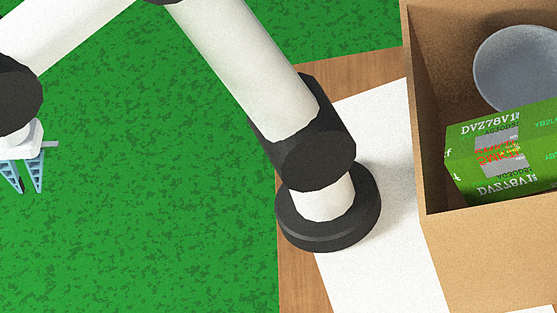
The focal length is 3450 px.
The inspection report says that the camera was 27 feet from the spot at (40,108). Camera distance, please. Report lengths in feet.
27 feet.
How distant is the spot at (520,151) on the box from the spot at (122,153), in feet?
Approximately 8 feet.
